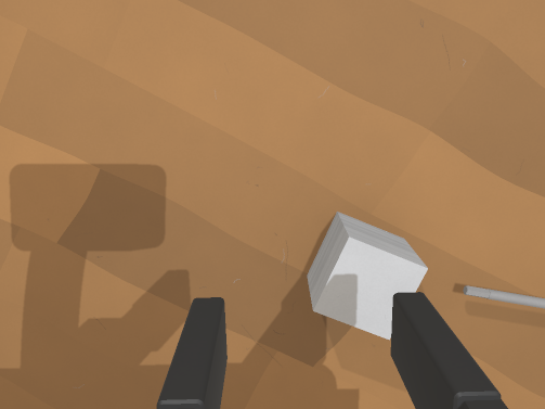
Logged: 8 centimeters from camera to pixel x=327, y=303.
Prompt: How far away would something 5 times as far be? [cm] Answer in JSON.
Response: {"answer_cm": 40}

